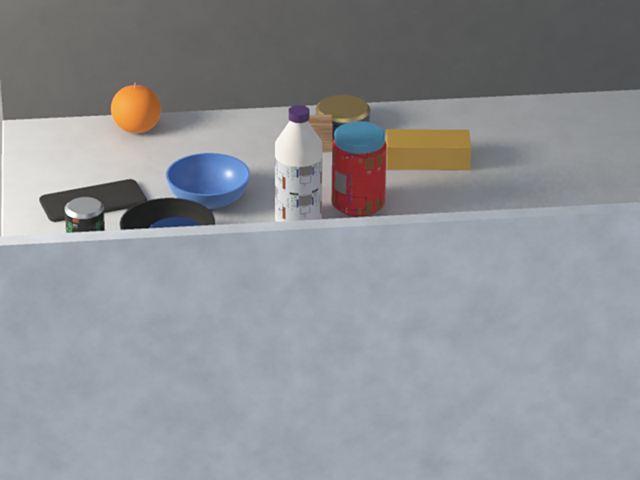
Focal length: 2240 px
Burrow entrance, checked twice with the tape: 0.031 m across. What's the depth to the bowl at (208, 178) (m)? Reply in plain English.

Somewhere near 3.35 m.

